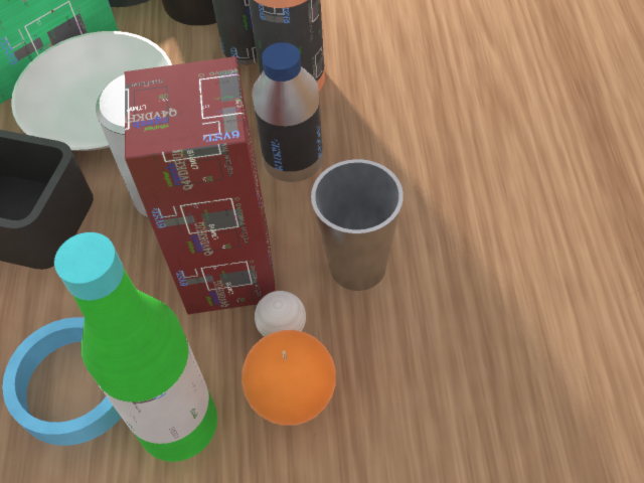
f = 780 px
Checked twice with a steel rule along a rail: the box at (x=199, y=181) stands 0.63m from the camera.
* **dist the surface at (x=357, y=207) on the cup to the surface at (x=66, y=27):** 0.467m
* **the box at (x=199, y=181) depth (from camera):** 0.63m
